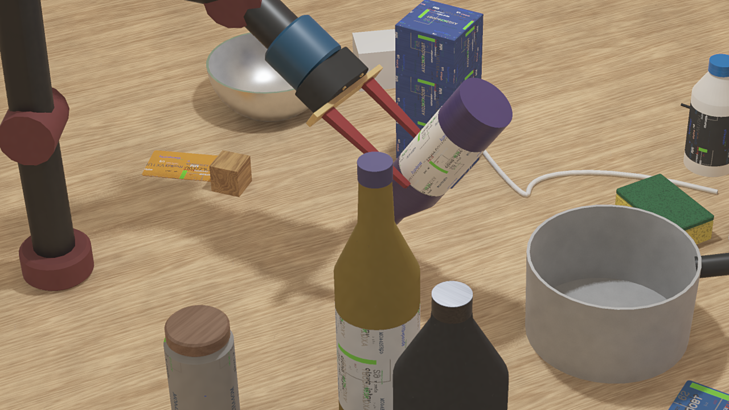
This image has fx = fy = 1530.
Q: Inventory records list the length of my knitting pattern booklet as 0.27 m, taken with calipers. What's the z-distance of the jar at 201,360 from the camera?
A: about 1.35 m
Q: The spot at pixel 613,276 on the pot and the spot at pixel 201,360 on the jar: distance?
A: about 0.49 m
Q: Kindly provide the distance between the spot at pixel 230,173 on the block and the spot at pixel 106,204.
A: about 0.15 m
